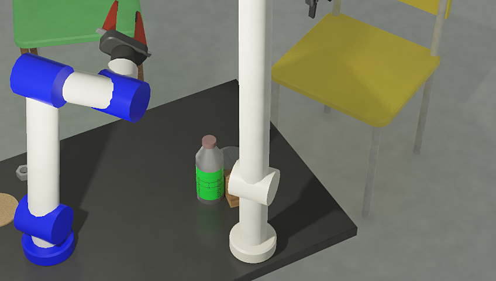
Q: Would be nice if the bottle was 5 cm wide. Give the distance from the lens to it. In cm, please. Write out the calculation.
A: Physical span ≈ 5.9 cm
Opposite edges: (196, 170), (223, 169)
Apparent span = sqrt((223 - 196)^2 + (170 - 169)^2) = 27 px
Focal length ≈ 1000 px
Depth = focal length * physical span / apparent span = 1000 * 5.9 / 27 = 218.5 cm
